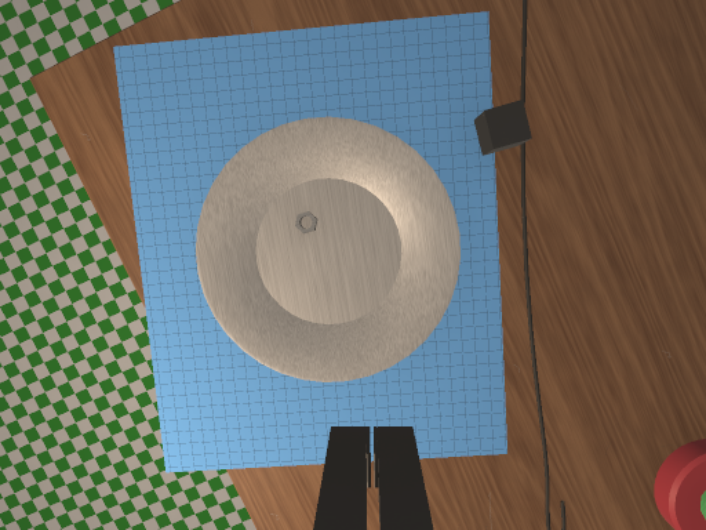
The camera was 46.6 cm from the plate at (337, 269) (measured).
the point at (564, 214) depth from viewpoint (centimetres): 45.8
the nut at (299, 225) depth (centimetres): 45.1
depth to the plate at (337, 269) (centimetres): 46.6
